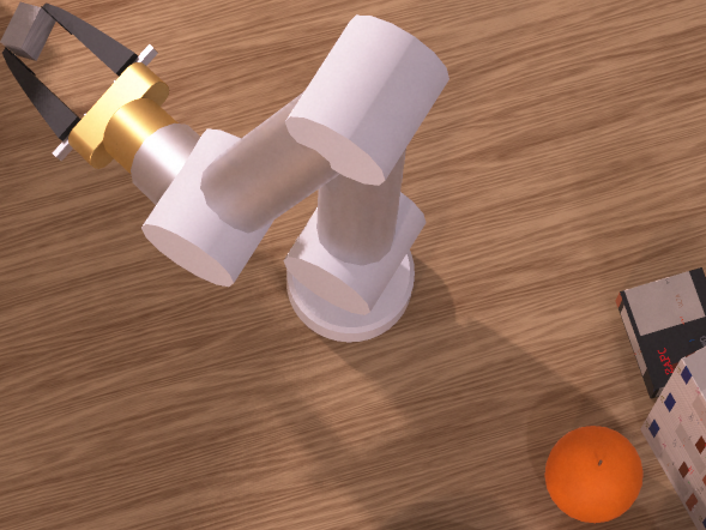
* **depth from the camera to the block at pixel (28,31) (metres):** 2.3
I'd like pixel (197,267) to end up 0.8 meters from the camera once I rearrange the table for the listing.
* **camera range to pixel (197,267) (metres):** 2.2
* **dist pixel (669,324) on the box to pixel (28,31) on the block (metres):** 0.6
